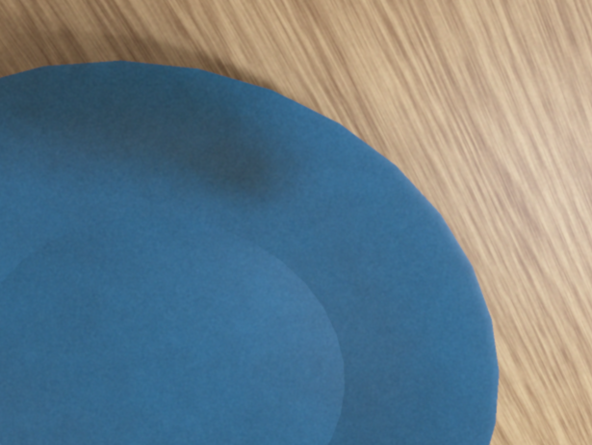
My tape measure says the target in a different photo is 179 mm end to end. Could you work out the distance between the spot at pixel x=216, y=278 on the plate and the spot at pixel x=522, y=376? Around 127 mm.
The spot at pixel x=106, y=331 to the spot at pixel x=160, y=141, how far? Around 77 mm.
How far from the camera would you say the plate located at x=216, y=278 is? Around 190 mm.
